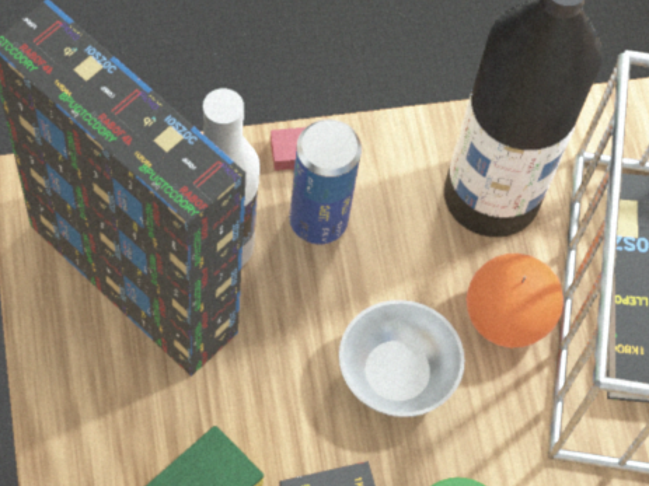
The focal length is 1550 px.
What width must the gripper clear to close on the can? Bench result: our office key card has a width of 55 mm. 51 mm
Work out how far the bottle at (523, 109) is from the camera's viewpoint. 1182 mm
